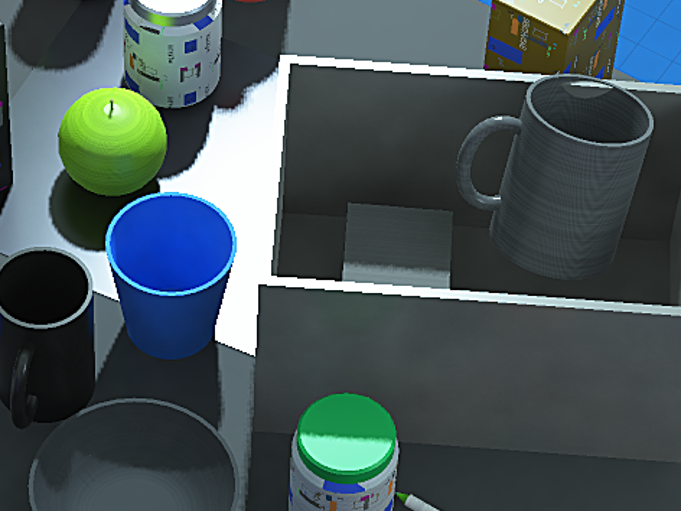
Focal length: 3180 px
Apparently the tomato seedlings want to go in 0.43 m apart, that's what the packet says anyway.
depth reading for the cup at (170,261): 2.27 m
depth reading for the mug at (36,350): 2.15 m
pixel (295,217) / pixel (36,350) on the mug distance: 0.27 m
